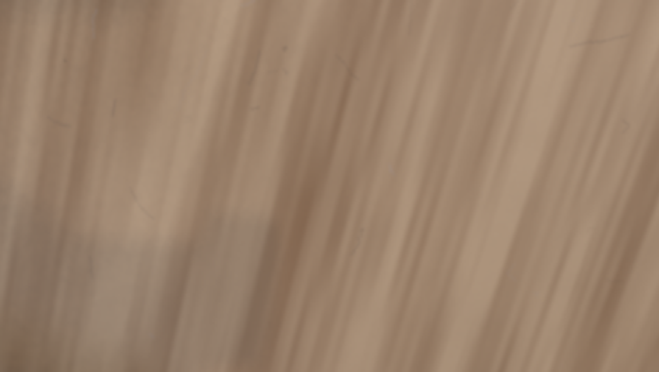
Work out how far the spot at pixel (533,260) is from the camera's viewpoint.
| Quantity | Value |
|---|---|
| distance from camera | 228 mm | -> 228 mm
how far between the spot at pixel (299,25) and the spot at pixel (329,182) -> approximately 38 mm
